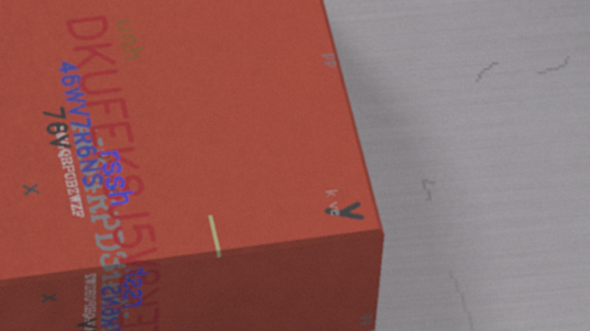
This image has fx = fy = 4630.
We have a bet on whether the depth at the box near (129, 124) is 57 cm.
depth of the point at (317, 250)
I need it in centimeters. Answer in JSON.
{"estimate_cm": 75.9}
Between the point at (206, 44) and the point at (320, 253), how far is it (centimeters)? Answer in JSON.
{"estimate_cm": 4.5}
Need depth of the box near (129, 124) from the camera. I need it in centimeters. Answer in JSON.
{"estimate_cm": 77}
